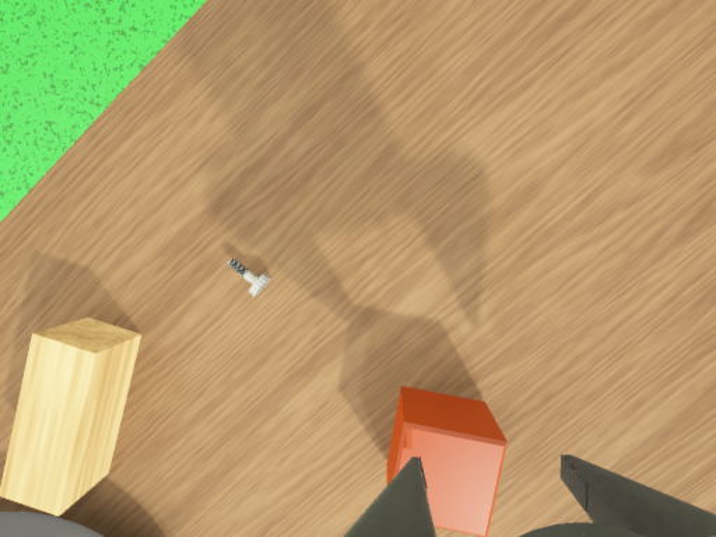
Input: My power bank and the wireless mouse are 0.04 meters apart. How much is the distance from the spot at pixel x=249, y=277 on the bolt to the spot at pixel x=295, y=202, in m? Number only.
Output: 0.042
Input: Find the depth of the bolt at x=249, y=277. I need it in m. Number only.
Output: 0.196
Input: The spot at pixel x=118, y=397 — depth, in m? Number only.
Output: 0.207
